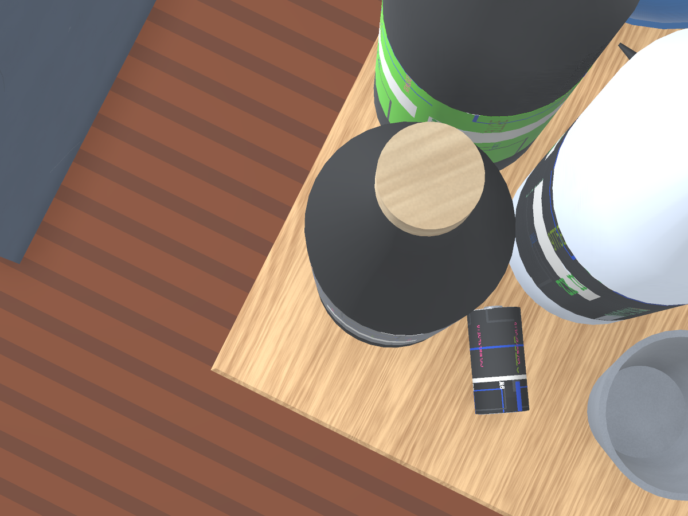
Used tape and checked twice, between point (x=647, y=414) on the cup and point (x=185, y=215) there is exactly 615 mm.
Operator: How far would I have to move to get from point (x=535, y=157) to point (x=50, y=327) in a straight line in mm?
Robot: I get 625 mm.
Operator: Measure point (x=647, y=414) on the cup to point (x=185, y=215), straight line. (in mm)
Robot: The stated value is 615 mm.
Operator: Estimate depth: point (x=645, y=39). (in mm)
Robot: It's 551 mm away.
